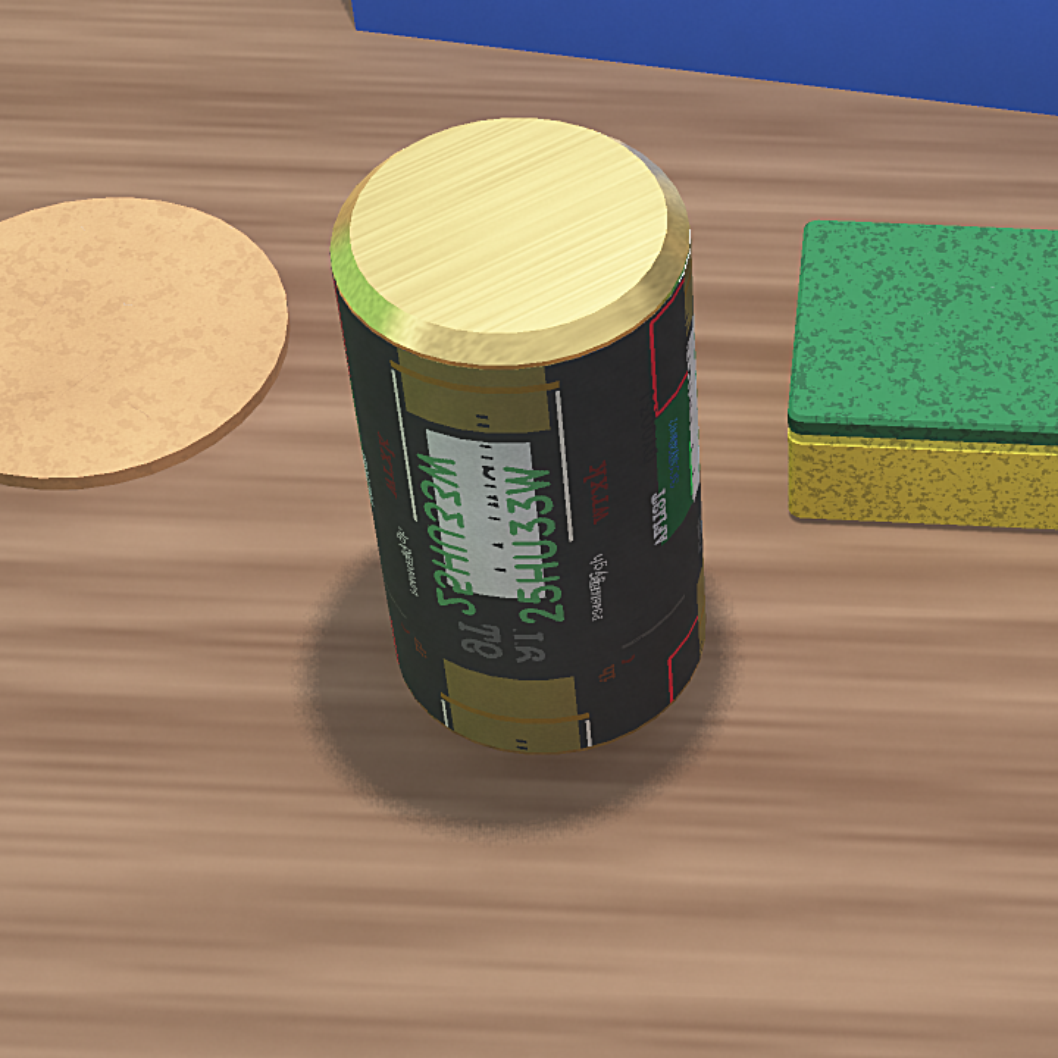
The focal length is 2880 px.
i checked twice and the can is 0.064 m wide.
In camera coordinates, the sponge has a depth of 0.627 m.
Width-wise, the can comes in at 0.064 m.
